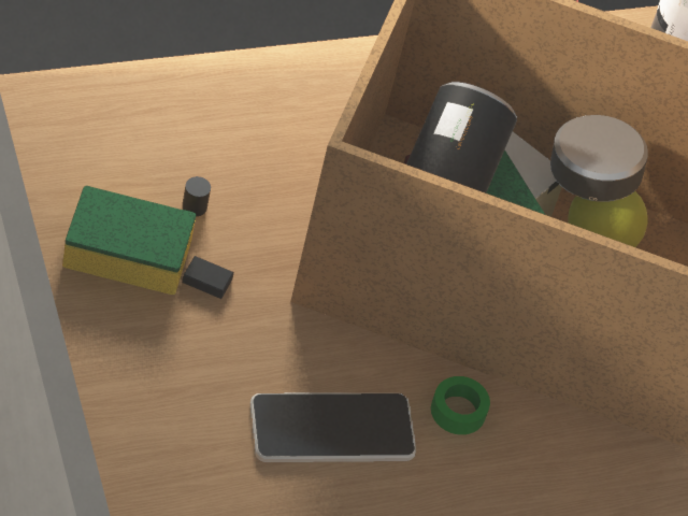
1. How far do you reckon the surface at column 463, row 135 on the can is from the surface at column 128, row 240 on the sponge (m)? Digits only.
0.31
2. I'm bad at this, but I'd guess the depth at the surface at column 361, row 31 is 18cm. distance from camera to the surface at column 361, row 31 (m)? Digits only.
3.48
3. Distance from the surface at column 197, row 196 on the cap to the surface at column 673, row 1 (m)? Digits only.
0.53
